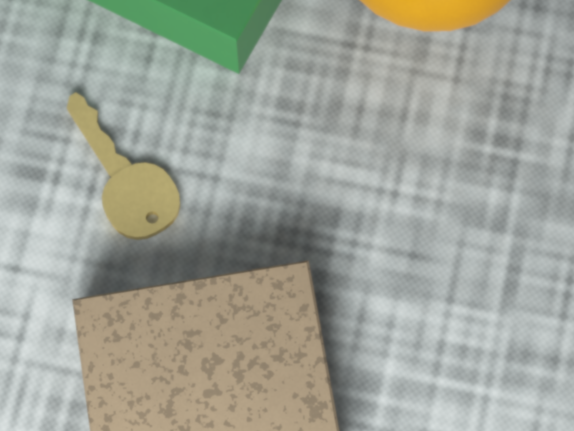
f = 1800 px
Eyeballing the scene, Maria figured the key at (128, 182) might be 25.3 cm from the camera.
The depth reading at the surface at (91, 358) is 52.9 cm.
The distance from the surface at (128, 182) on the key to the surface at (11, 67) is 5.6 cm.
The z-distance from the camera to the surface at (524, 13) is 58.7 cm.
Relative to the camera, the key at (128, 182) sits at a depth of 56.6 cm.
